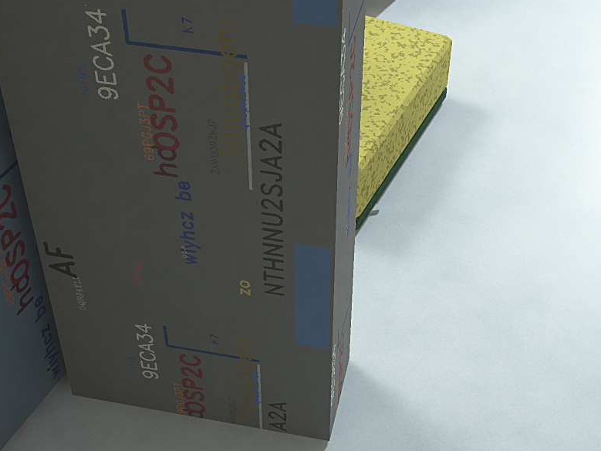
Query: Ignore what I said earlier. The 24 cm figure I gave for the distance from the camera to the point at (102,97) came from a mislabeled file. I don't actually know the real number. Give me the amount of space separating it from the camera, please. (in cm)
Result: About 27.2 cm
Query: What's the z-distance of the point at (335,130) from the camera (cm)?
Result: About 26.3 cm
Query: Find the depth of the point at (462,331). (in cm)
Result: About 38.7 cm
